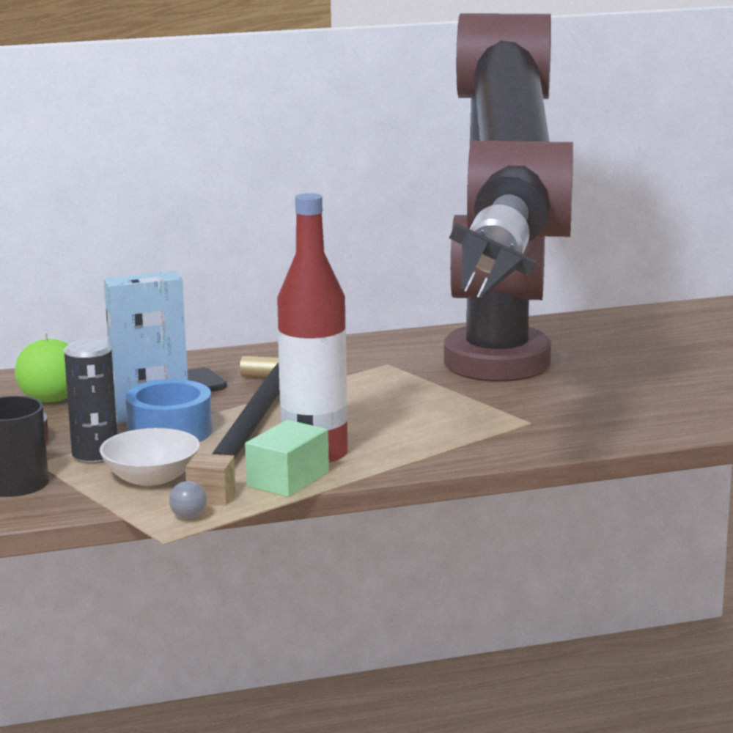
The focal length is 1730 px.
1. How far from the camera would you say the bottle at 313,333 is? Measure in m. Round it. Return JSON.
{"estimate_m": 1.9}
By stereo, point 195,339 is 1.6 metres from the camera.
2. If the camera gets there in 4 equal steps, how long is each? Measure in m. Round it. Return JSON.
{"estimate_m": 0.4}
